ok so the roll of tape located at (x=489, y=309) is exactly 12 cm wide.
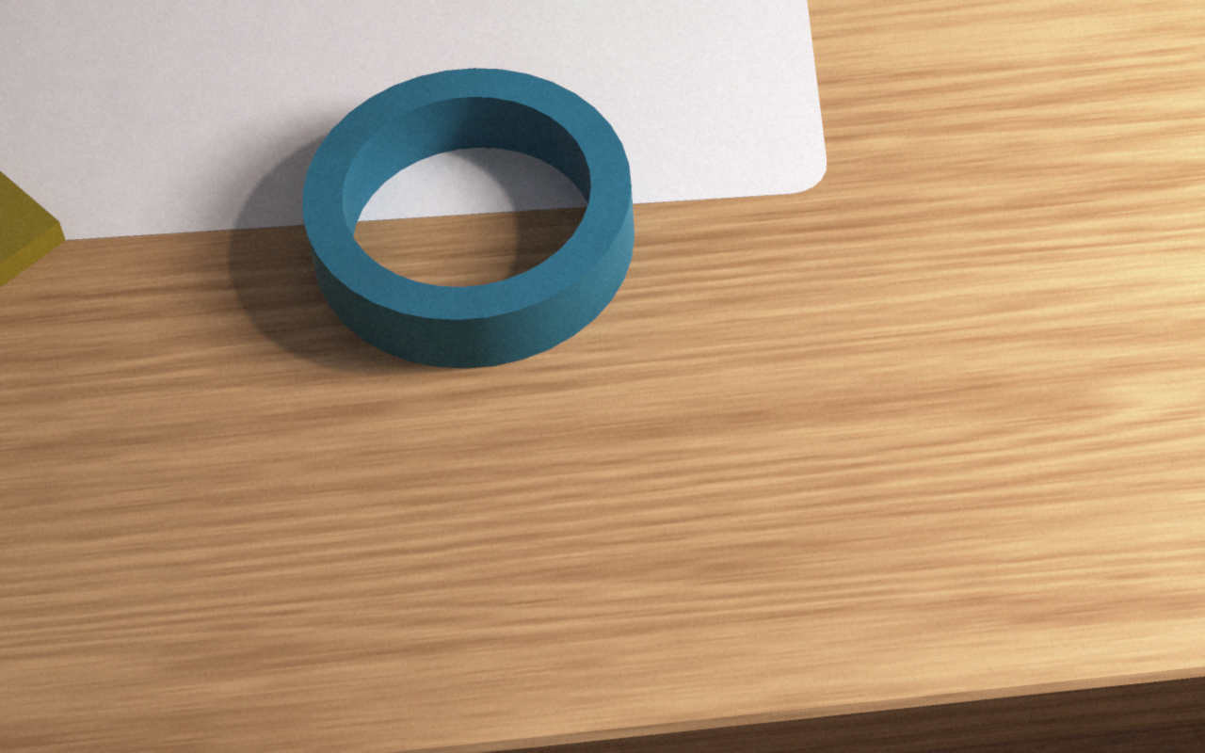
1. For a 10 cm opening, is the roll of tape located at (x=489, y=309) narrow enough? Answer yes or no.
No.
